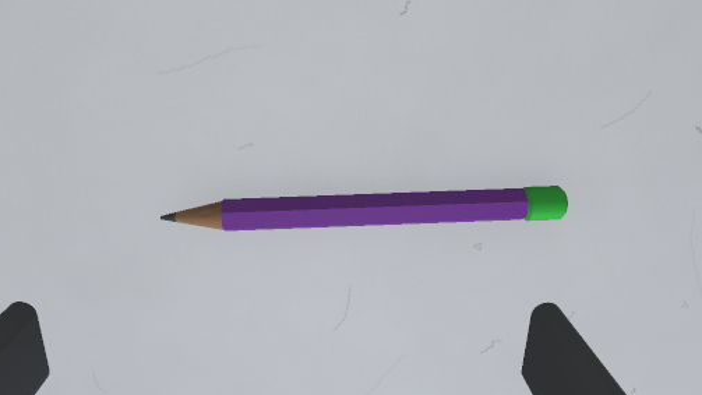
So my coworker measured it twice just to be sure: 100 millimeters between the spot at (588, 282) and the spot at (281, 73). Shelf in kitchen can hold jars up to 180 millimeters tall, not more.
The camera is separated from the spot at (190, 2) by 111 millimeters.
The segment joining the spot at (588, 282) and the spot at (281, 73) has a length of 100 millimeters.
